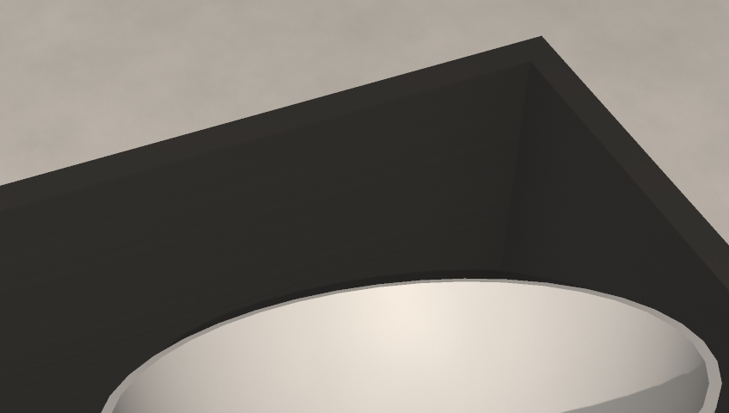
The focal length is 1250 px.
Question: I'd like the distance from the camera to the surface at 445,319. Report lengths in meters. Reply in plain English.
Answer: Depth: 0.399 metres.

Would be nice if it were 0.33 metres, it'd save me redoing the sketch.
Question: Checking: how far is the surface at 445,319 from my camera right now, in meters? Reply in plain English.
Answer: The depth is 0.399 metres.

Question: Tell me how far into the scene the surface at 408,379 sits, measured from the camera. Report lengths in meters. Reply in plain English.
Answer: I'd estimate 0.396 metres.

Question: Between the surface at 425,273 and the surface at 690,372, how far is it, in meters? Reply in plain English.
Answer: About 0.173 metres apart.

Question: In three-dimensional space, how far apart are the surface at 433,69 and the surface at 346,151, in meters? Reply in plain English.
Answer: About 0.041 metres, straight-line.

